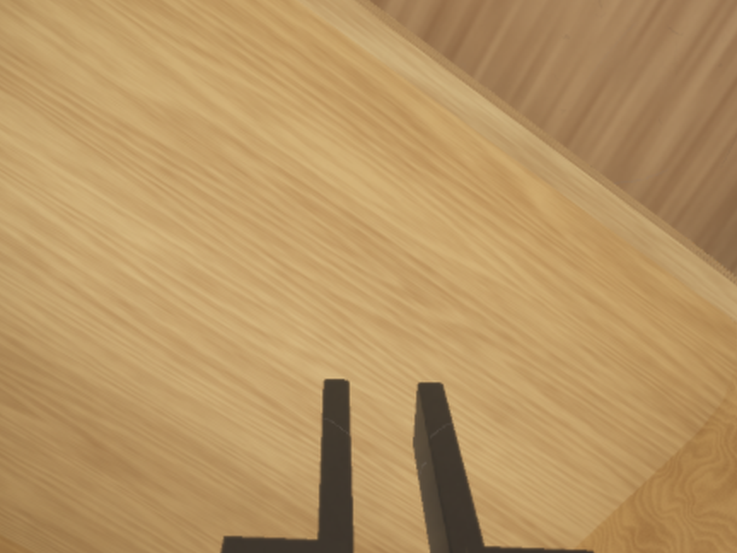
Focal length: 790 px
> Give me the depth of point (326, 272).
The camera is 26 cm from point (326, 272).
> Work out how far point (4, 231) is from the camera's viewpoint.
25.1 cm or so.
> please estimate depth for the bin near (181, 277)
I'd estimate 25.9 cm.
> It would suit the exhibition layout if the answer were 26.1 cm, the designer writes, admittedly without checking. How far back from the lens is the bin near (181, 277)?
About 25.9 cm.
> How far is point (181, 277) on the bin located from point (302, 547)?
Close to 17.9 cm.
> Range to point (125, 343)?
26.8 cm.
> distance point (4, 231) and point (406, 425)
Just about 15.3 cm.
